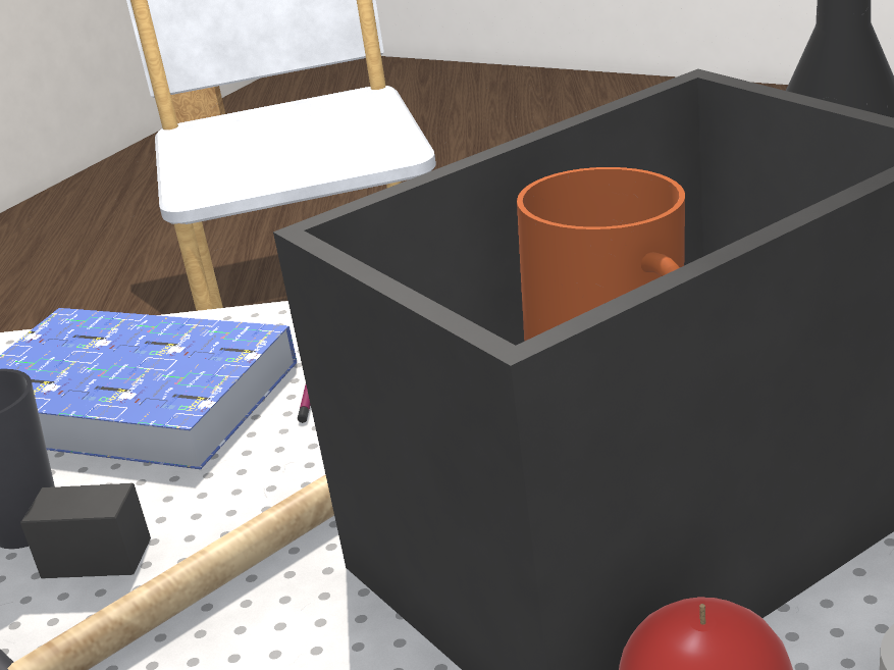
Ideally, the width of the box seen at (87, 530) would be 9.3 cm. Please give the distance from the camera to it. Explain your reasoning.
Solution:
Actual span ~ 7.3 cm
Opposite edges: (24, 534), (147, 528)
Span in pixels = sqrt((147 - 24)**2 + (534 - 528)**2) = 123 px
Focal length ~ 1320 px
Depth = focal length * actual span / span in pixels = 1320 * 7.3 / 123 = 78.3 cm
